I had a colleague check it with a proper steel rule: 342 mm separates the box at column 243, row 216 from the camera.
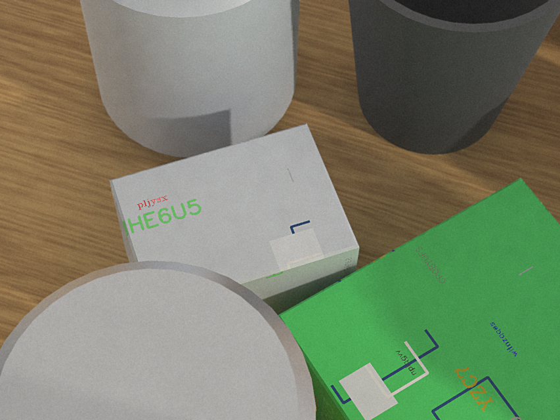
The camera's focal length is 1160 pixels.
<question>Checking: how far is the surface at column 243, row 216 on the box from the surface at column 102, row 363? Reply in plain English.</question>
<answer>As the crow flies, the surface at column 243, row 216 on the box to the surface at column 102, row 363 is 97 mm.</answer>
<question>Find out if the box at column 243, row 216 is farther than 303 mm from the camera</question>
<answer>yes</answer>
